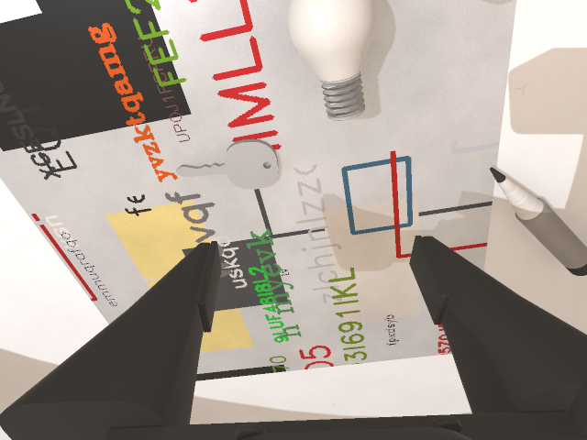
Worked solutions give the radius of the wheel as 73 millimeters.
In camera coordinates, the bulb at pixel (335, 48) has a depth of 138 millimeters.
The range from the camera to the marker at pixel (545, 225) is 203 millimeters.
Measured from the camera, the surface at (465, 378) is 97 millimeters away.
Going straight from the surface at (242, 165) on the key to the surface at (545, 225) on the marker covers 161 millimeters.
